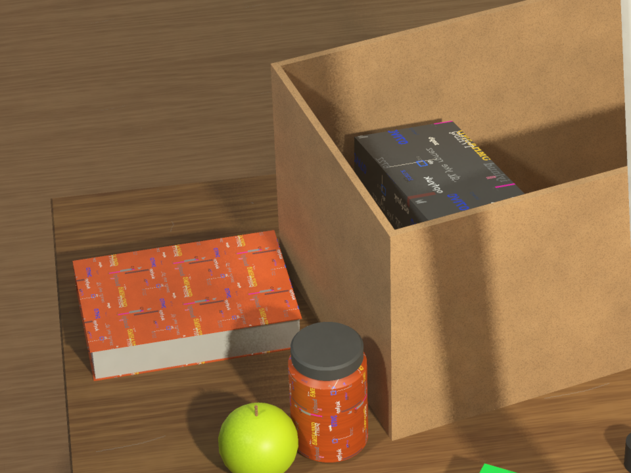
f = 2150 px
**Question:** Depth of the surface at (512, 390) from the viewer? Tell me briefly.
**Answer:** Around 1.82 metres.

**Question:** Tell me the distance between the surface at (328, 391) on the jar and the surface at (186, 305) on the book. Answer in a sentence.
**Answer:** The distance is about 0.22 metres.

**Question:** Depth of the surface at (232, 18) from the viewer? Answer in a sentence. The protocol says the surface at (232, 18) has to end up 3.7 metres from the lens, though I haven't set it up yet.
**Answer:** It's 3.44 metres away.

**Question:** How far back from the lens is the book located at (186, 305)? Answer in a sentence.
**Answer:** That's 1.89 metres.

